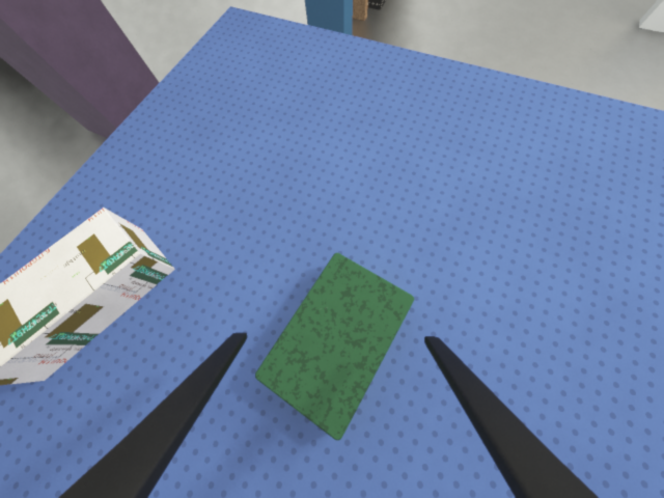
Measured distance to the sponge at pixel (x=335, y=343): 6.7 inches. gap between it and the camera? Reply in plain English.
6.7 inches, going by the figure you gave.
